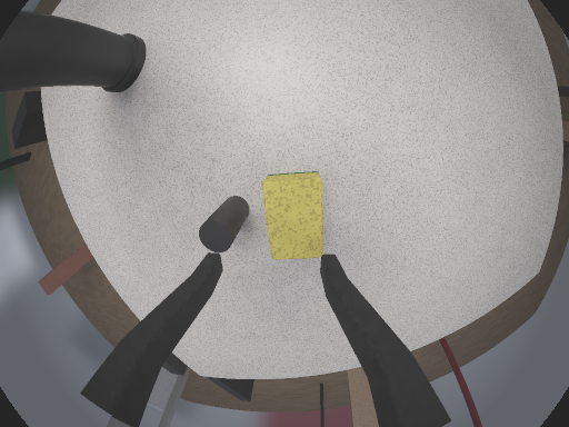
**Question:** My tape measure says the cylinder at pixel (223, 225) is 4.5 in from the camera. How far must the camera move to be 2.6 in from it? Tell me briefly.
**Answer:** That comes to 1.9 in.

